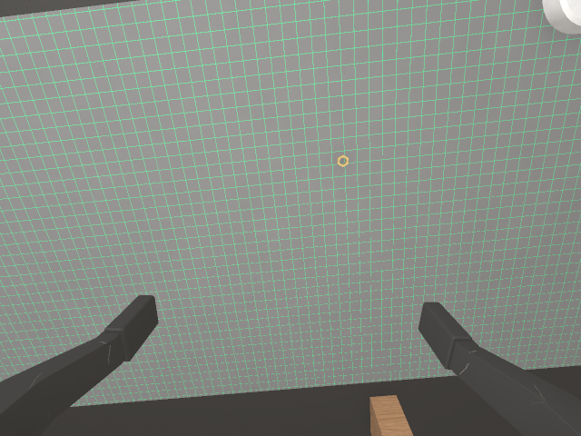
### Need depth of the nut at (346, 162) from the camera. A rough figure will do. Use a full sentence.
In camera coordinates, the nut at (346, 162) has a depth of 31 centimetres.

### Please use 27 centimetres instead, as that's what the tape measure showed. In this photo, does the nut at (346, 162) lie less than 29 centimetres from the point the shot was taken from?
yes

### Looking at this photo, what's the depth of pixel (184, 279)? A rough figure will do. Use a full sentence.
Relative to the camera, pixel (184, 279) sits at a depth of 32 centimetres.

